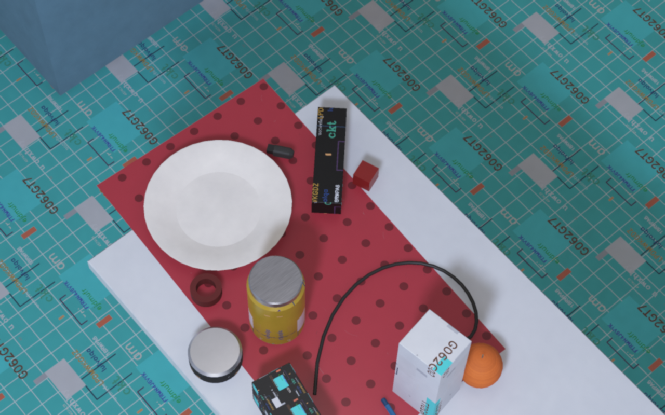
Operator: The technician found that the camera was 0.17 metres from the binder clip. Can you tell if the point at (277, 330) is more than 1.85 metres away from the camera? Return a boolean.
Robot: True
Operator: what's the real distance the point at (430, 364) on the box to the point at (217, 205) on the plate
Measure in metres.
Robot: ~0.52 metres.
